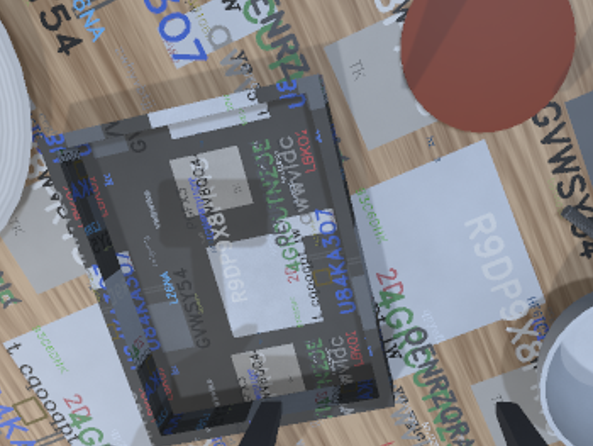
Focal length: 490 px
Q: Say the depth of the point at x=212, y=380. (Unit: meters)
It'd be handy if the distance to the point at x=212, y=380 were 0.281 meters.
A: 0.33 meters
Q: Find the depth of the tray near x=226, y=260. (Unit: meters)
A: 0.305 meters
